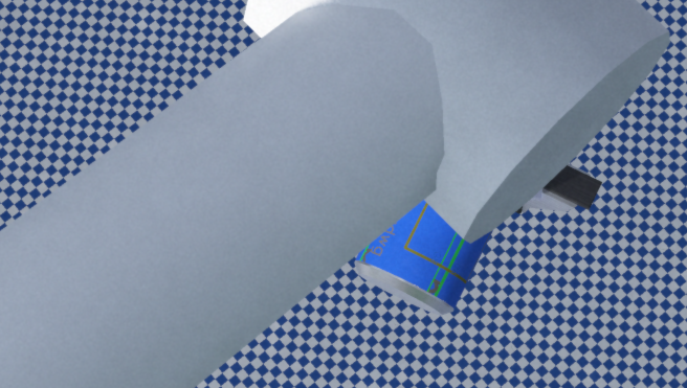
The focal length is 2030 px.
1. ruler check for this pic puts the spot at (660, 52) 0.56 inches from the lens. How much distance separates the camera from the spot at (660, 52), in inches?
I think there's been a mix-up: it looks like 27.4 inches, not 0.56 inches.
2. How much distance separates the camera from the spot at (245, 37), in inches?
The spot at (245, 37) sits about 84.1 inches away.
